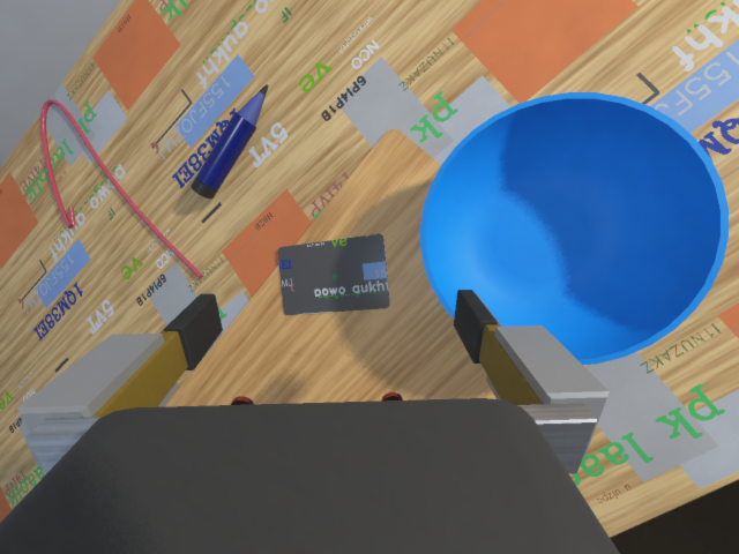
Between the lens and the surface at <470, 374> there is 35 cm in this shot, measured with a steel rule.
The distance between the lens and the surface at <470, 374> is 35 cm.
